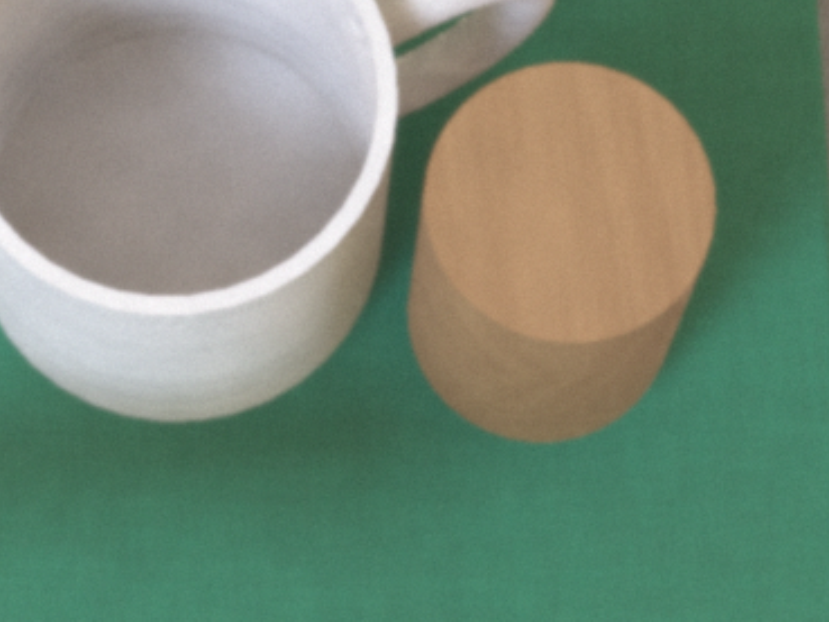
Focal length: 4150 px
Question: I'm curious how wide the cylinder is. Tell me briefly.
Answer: 46 mm, roughly.

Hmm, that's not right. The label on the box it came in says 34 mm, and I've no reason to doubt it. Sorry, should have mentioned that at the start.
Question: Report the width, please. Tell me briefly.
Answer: 34 mm wide.

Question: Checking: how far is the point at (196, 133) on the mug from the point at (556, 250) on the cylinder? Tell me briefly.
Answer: 77 mm

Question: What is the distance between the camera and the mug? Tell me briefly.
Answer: 570 mm from the camera.

